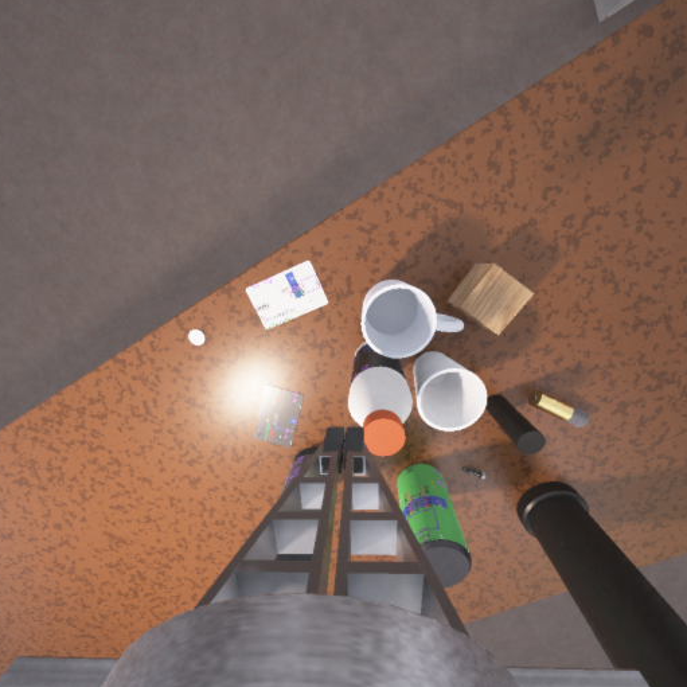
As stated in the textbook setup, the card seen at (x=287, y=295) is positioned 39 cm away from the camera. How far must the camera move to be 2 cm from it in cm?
37

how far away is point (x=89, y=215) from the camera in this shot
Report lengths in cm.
135.5

